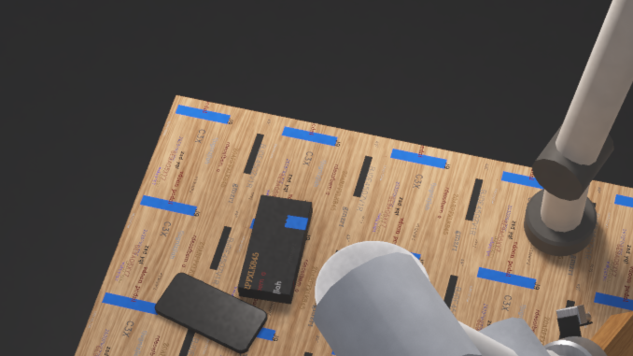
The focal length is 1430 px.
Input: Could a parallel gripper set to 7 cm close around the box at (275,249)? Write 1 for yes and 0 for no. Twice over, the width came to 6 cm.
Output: 1
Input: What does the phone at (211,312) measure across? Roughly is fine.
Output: about 5 cm
